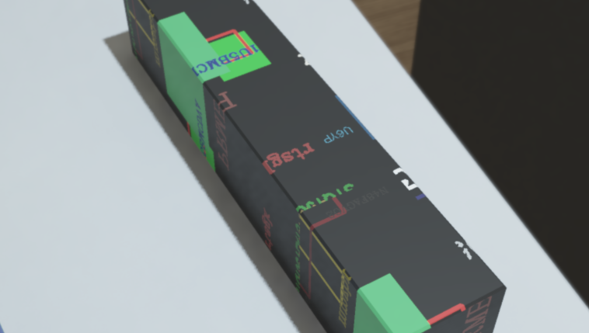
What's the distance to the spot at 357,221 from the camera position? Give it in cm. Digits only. 26.7
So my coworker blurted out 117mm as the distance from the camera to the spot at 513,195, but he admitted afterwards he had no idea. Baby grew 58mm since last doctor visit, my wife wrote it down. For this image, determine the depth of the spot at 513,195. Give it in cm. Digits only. 107.1
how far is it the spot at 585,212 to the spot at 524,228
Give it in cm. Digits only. 65.6
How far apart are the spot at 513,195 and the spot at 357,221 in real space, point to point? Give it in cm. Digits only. 84.1
